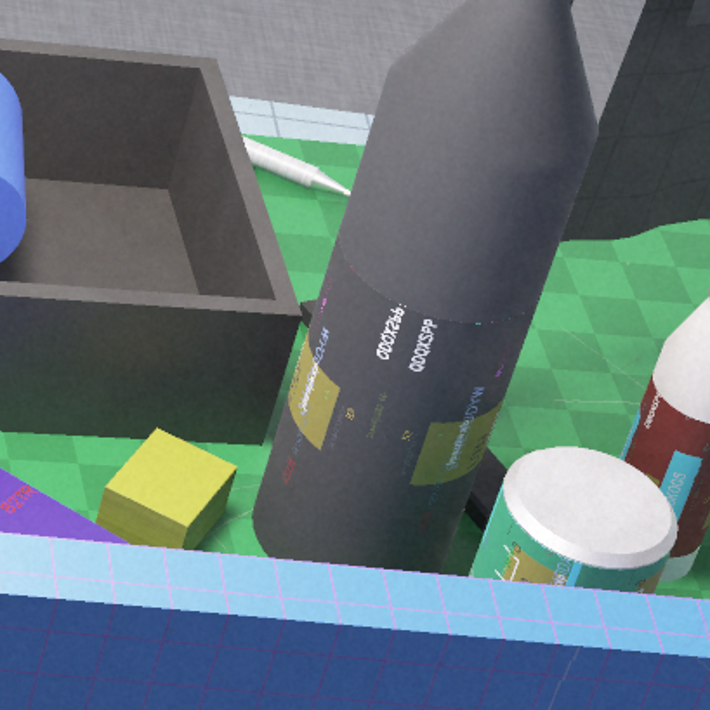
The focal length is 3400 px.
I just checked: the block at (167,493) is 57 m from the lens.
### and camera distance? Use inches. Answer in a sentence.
Roughly 57 inches. The 57 m figure must have the wrong number or unit.

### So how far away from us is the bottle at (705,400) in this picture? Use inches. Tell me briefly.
58 inches or so.

